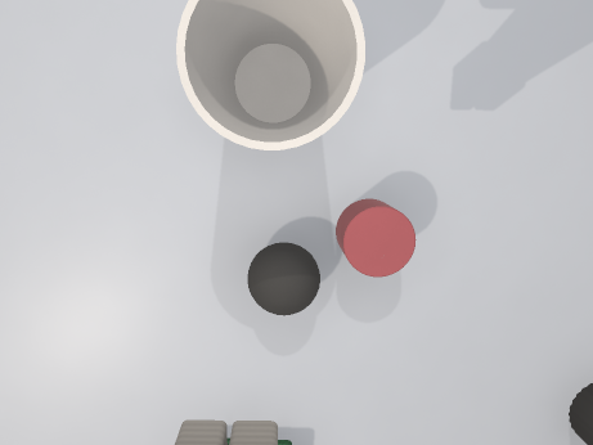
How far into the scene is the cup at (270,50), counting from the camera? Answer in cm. About 25.3 centimetres
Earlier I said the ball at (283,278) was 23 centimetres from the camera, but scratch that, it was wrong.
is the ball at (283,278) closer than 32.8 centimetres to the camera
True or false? True
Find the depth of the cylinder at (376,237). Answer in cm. About 24.3 centimetres
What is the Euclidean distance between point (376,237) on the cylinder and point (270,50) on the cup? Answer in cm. About 11.3 centimetres
